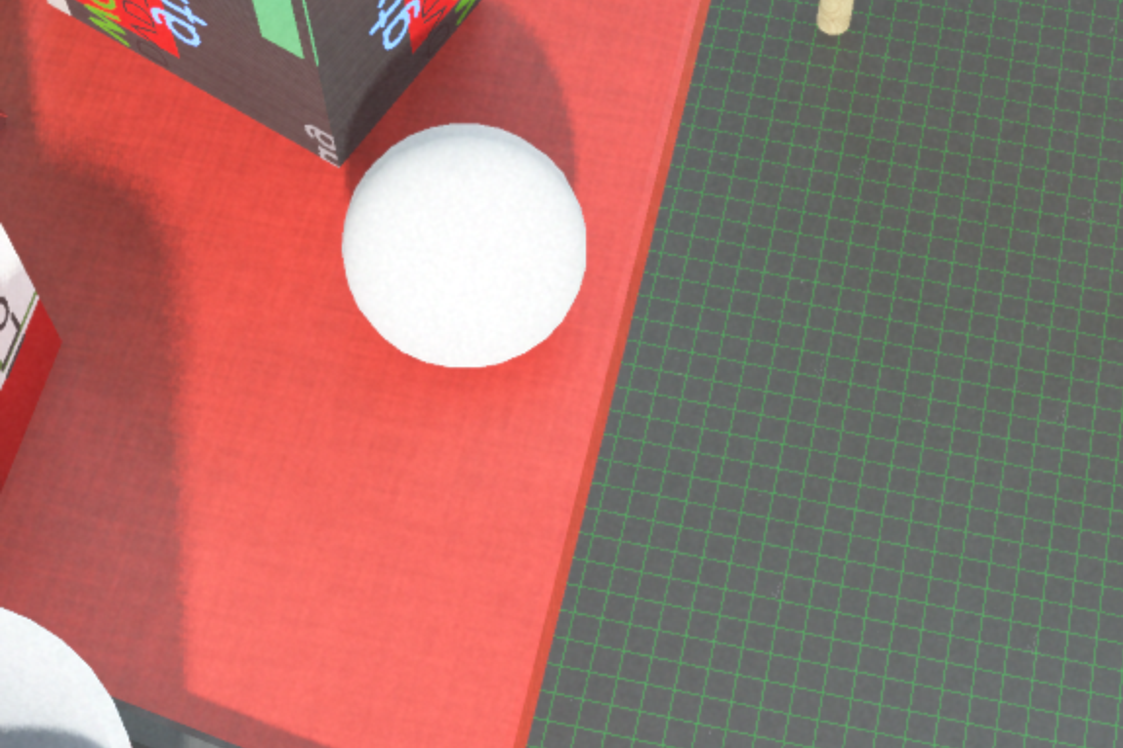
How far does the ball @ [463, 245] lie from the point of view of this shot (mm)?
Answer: Somewhere near 428 millimetres.
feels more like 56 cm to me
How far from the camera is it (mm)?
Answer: I'd say 428 millimetres.
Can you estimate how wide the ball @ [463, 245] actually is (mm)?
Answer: 55 millimetres wide.
